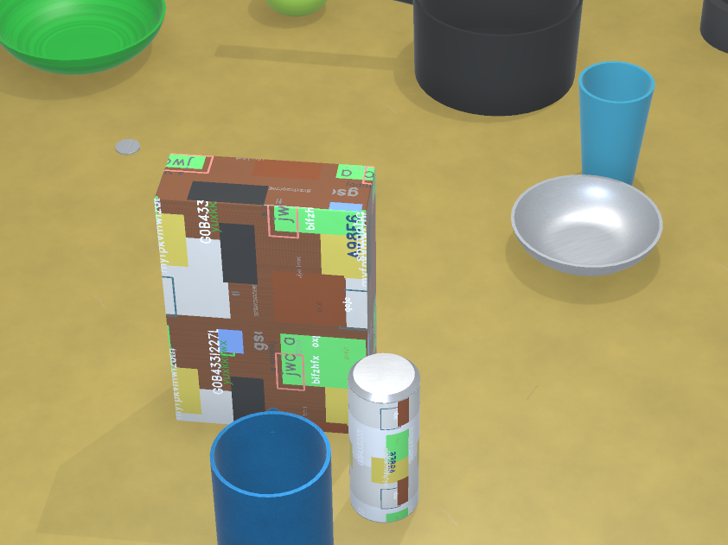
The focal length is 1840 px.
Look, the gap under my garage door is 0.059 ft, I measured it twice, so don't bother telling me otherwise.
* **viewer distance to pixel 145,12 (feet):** 6
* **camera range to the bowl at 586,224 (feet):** 6
